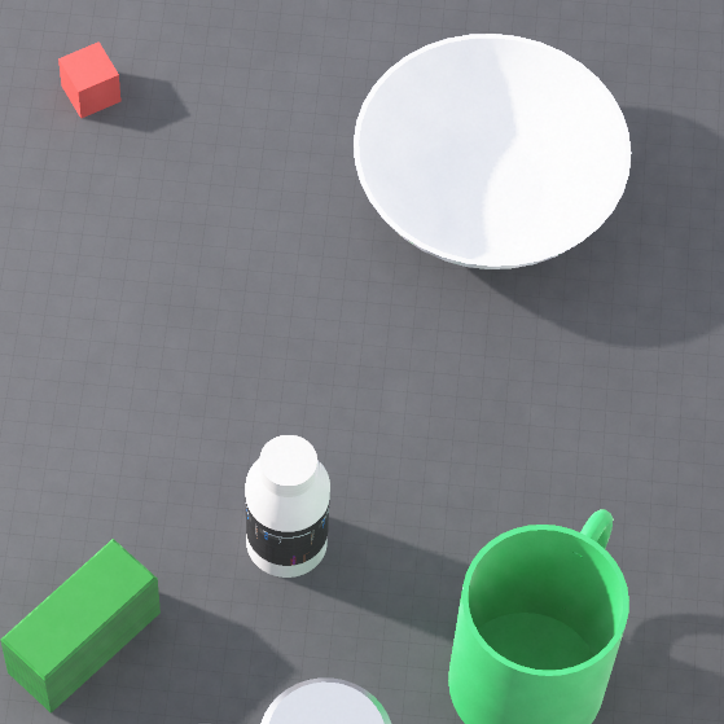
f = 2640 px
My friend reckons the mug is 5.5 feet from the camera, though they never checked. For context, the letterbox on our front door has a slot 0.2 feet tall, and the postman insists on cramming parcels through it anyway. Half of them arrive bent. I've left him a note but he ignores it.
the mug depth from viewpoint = 4.7 feet
